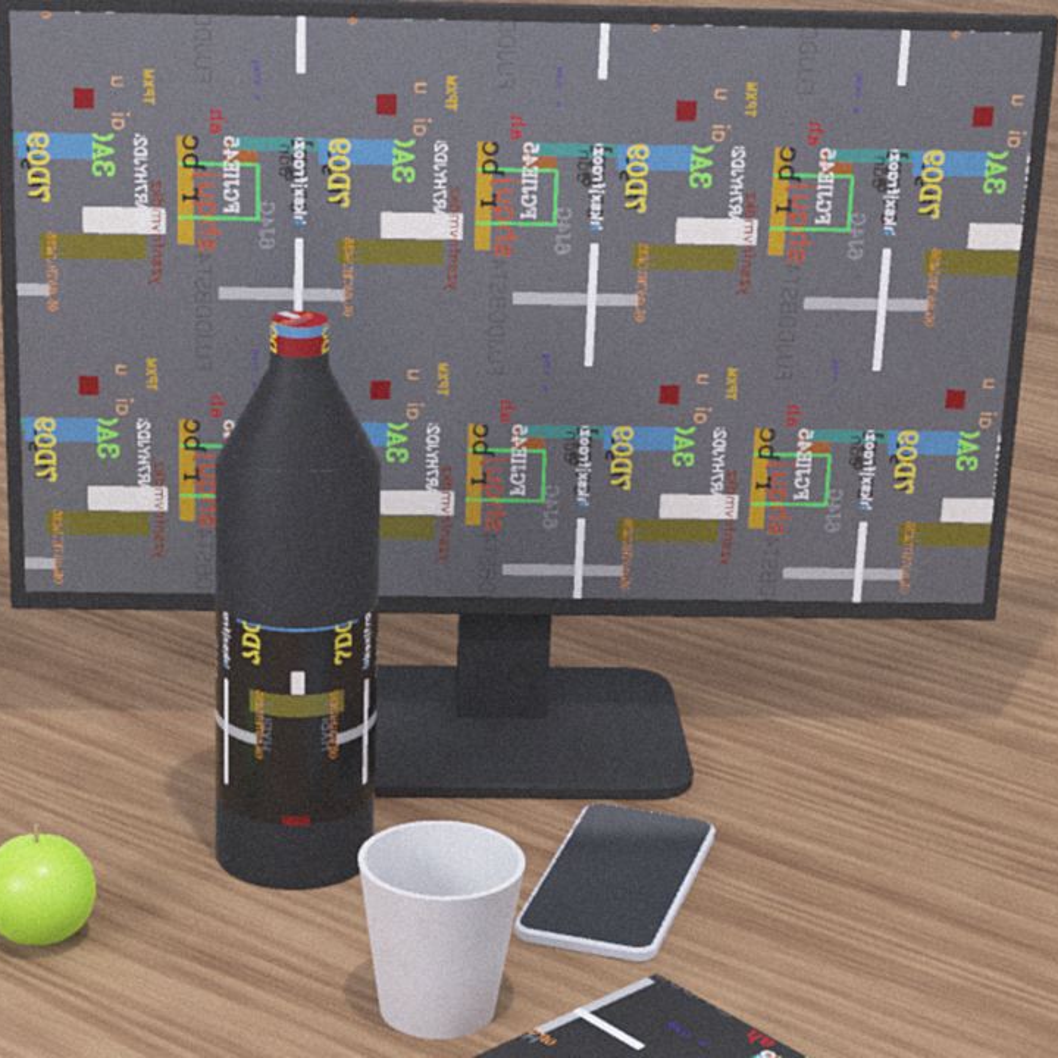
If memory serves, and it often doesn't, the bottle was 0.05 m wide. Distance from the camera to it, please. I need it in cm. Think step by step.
Physical size ≈ 8.6 cm
Edges: (215, 600), (378, 600)
Apparent size = 378 - 215 = 163 px
Focal length ≈ 2880 px
Depth = focal length · physical size / apparent size = 2880 · 8.6 / 163 = 152.0 cm
